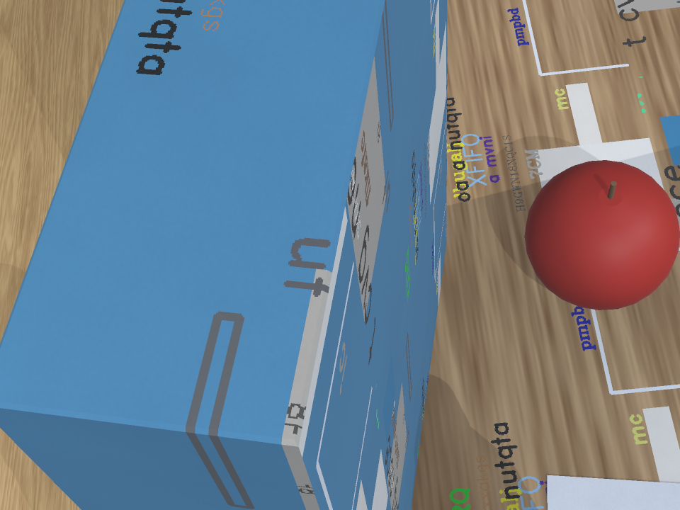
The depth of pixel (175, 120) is 8 inches.
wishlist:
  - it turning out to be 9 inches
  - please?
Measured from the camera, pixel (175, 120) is 8 inches away.
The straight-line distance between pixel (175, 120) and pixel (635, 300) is 12 inches.
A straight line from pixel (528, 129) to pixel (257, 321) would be 16 inches long.
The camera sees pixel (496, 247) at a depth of 20 inches.
